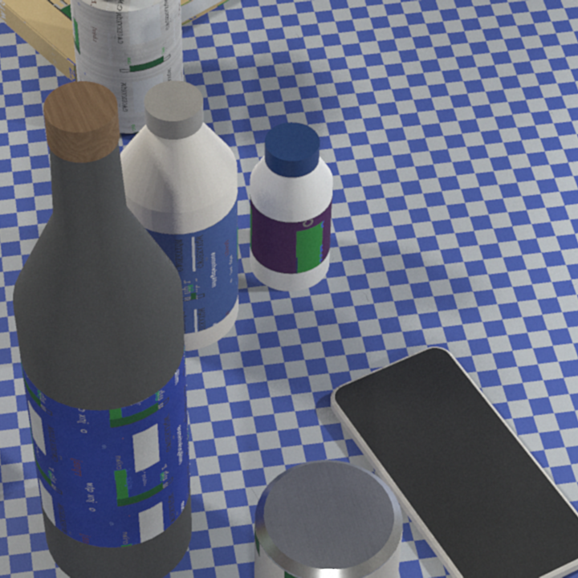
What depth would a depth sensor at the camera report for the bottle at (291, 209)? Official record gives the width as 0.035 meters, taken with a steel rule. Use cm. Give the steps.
Actual size = 3.5 cm (given)
Edge pixels: (250, 205), (331, 208)
Size in the image = √((331 − 250)² + (208 − 205)²) = 81 px
Focal length ≈ 1950 px
Depth = focal length × actual size ÷ size in the image = 1950 × 3.5 ÷ 81 = 84.3 cm
